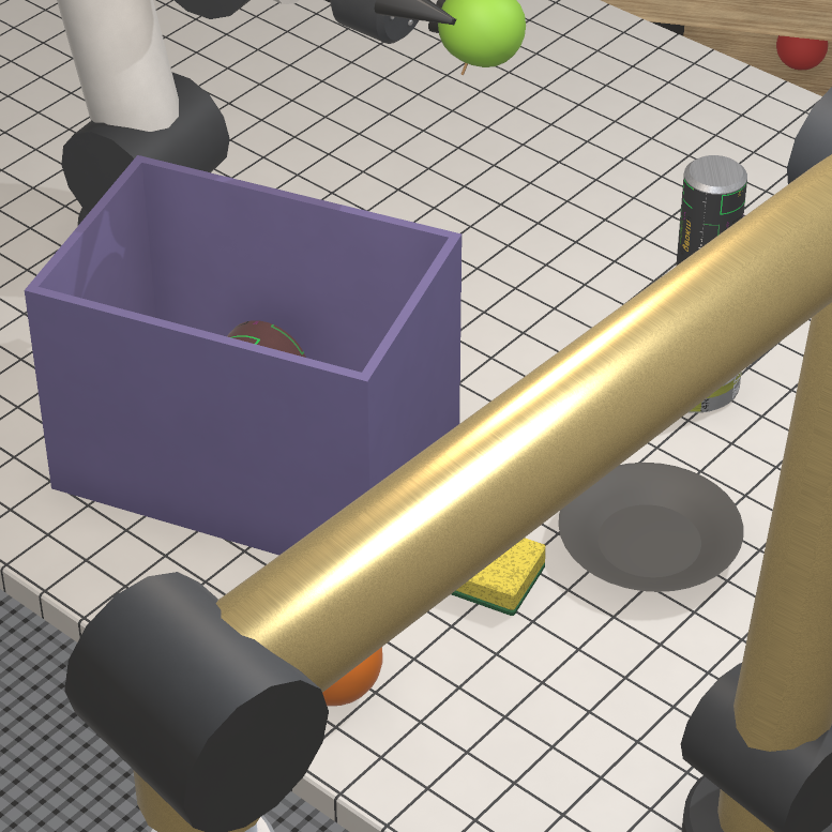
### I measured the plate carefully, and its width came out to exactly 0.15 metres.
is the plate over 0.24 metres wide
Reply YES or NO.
NO

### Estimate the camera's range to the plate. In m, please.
2.02

